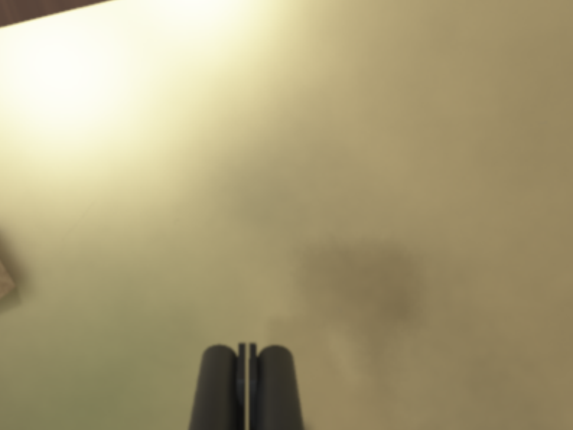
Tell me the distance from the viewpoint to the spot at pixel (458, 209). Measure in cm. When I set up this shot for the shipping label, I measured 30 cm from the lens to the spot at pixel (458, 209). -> 30 cm
